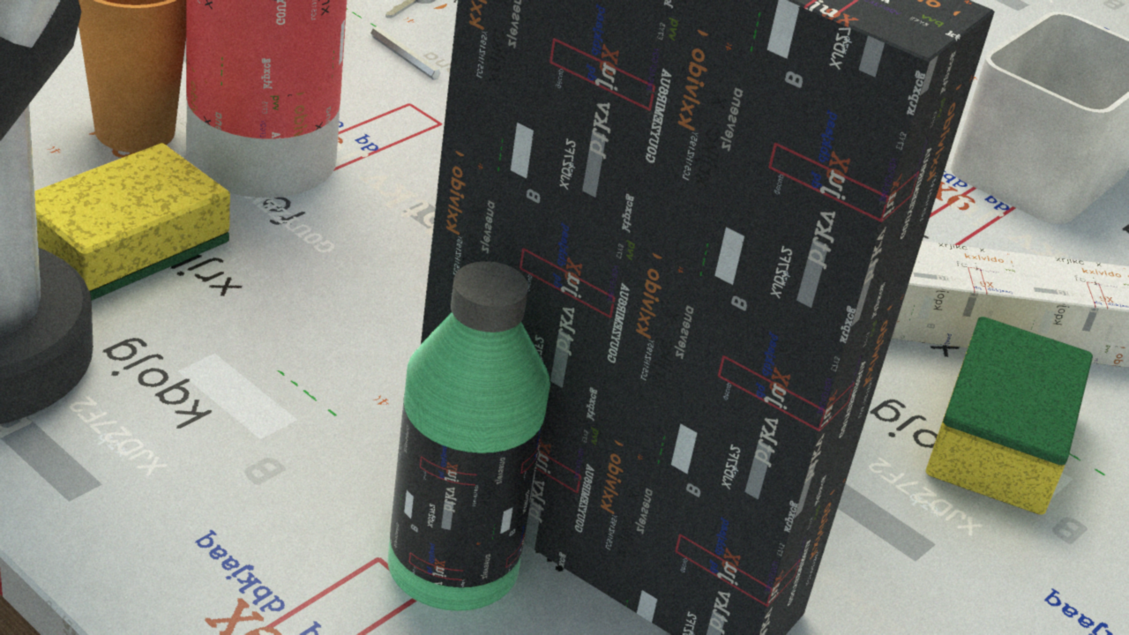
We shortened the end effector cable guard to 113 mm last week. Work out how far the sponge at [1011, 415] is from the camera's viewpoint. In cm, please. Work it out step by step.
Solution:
Real size ~ 6.2 cm
Edges: (952, 394), (1073, 436)
Size in pixels = sqrt((1073 - 952)**2 + (436 - 394)**2) = 128 px
Focal length ~ 1750 px
Distance = focal length * real size / size in pixels = 1750 * 6.2 / 128 = 84.8 cm
